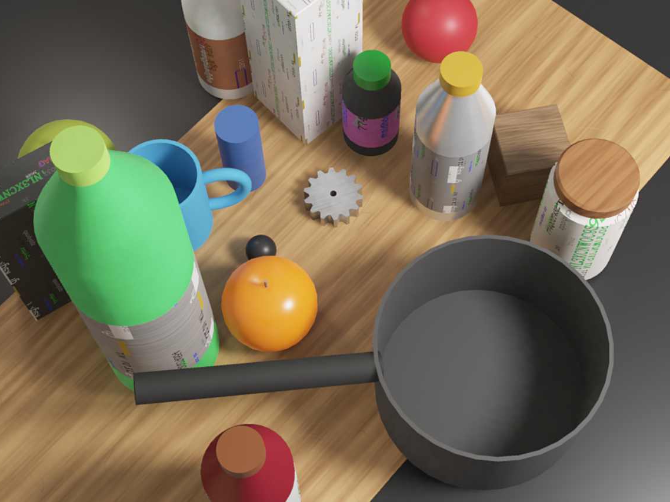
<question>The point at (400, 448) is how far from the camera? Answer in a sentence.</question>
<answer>The range from the camera to the point at (400, 448) is 865 mm.</answer>
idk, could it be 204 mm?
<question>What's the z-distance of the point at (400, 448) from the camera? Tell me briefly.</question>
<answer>The depth of the point at (400, 448) is 865 mm.</answer>
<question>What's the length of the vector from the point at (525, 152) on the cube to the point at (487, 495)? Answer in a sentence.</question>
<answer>Measured point to point, the point at (525, 152) on the cube and the point at (487, 495) are 272 mm apart.</answer>
